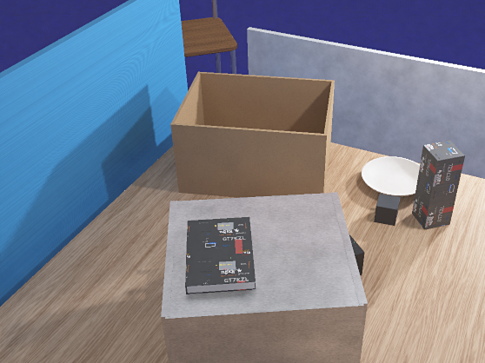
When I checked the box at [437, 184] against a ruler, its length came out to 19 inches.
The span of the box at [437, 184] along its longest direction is 19 inches.
